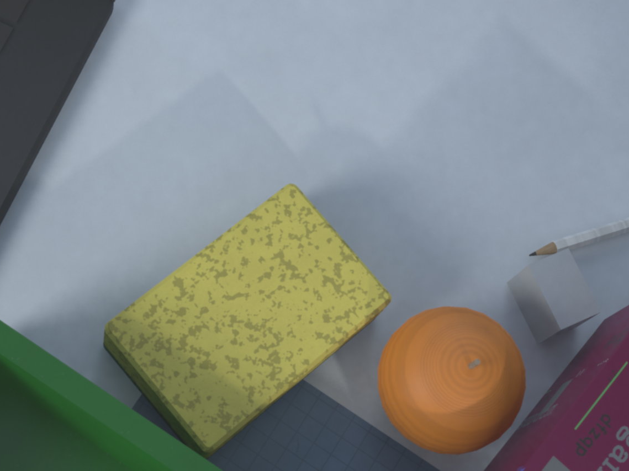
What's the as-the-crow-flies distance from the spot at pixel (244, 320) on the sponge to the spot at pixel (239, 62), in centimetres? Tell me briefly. Roughly 14.9 centimetres.
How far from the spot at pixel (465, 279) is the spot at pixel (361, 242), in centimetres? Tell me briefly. They're about 5.5 centimetres apart.
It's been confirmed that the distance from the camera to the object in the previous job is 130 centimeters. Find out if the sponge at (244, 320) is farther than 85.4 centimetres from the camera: Nope.
